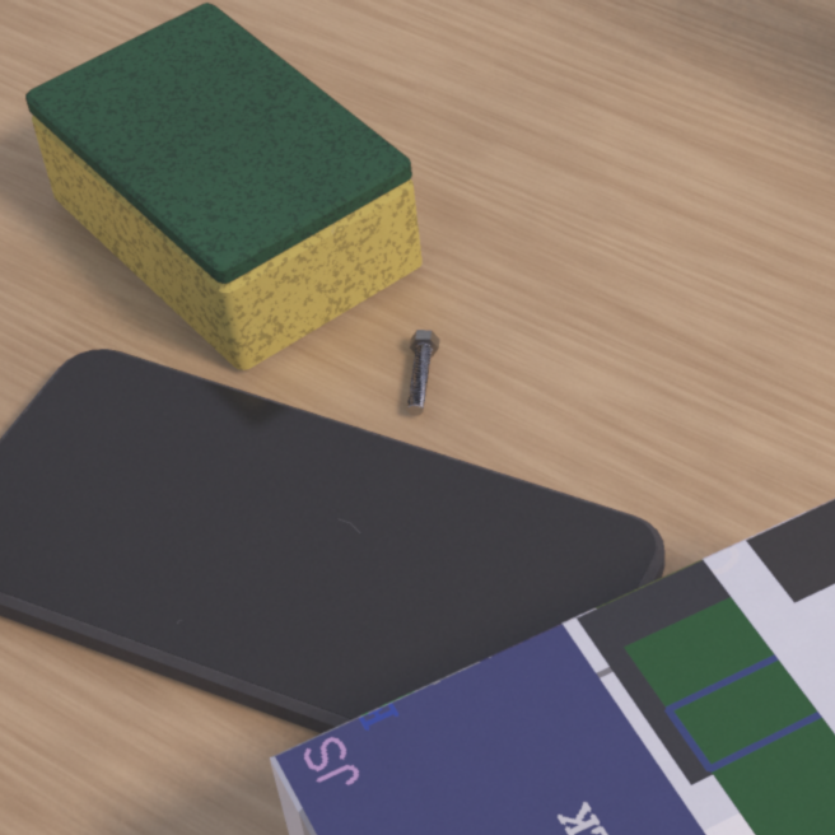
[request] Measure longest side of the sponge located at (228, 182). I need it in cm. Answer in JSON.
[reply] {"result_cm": 9.4}
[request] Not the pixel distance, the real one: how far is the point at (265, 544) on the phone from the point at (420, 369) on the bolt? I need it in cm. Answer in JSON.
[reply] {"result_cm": 6.3}
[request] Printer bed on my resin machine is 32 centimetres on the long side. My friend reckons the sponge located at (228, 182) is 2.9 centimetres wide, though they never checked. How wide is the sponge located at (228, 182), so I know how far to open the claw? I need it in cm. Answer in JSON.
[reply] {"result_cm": 6.5}
